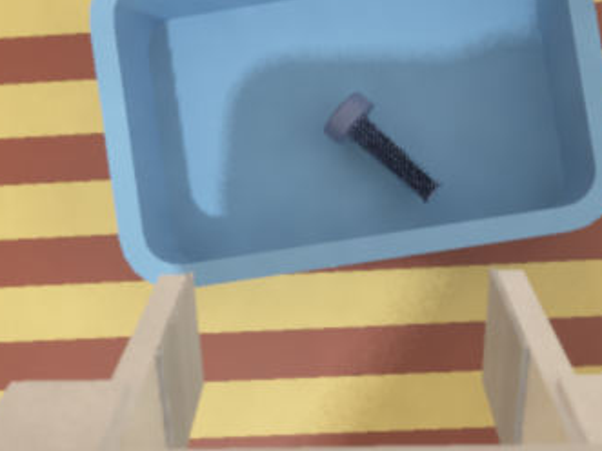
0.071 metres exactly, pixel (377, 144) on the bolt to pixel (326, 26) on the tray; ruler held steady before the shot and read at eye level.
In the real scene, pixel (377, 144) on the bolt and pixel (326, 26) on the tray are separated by 0.071 metres, point to point.
